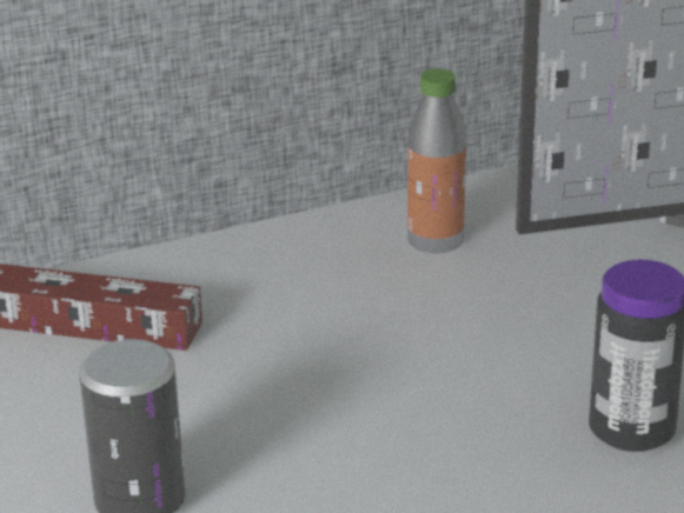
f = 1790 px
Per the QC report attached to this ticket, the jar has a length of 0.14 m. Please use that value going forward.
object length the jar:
0.14 m
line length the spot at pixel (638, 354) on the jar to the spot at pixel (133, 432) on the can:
0.35 m
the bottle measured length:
0.16 m
